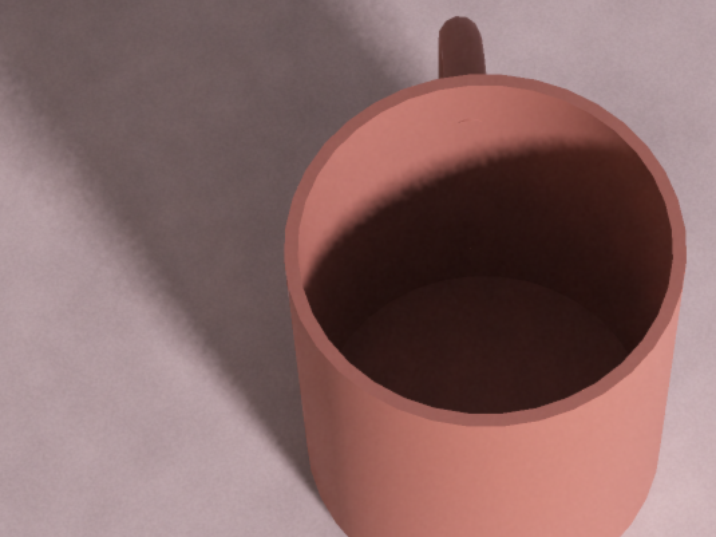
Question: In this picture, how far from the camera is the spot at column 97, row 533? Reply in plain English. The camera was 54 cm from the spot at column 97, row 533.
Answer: That's given as 54 cm.

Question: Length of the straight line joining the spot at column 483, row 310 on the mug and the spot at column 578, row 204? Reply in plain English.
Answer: Straight line: 4.3 cm.

